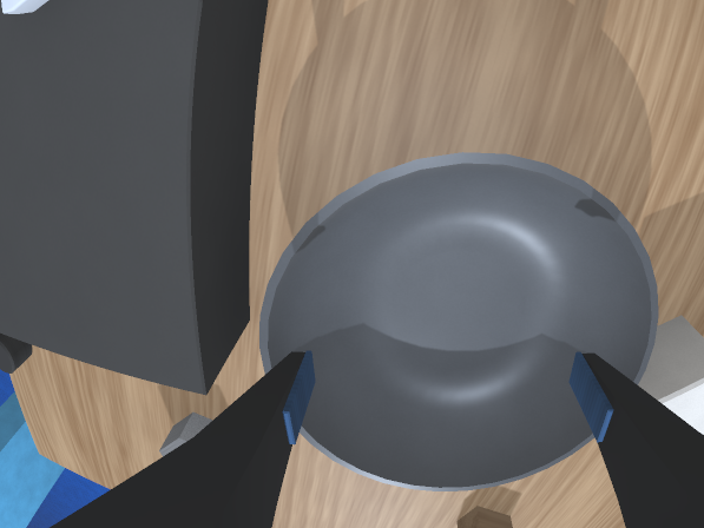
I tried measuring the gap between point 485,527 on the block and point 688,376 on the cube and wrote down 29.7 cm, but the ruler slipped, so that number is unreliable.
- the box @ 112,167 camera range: 10.8 cm.
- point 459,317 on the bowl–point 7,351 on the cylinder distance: 24.8 cm.
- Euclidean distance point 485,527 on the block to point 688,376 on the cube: 14.7 cm.
